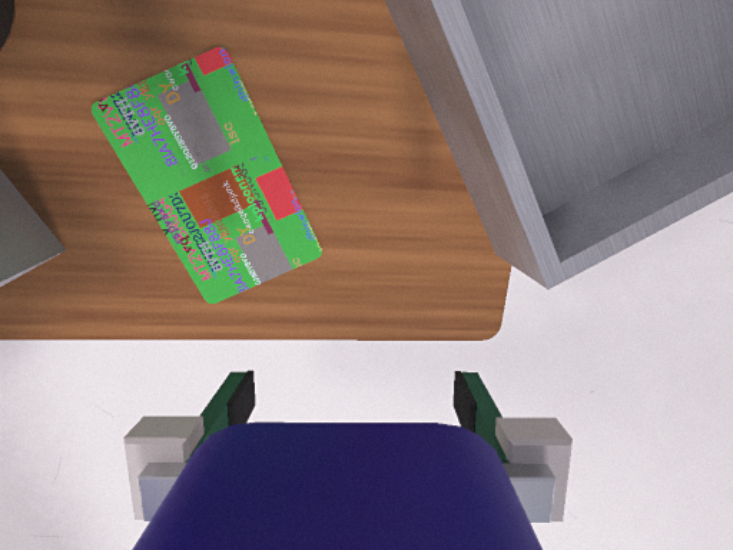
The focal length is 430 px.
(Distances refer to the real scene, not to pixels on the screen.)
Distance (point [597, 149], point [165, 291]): 190 millimetres
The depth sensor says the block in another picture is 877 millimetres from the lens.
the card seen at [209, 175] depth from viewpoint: 167 millimetres
